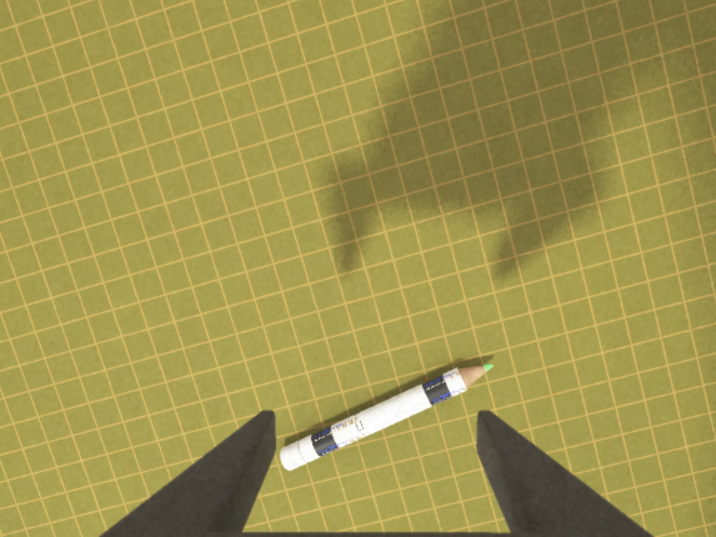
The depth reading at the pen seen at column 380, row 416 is 231 mm.
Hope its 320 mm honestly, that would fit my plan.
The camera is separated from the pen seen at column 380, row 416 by 231 mm.
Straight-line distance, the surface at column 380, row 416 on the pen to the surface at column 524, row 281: 89 mm.
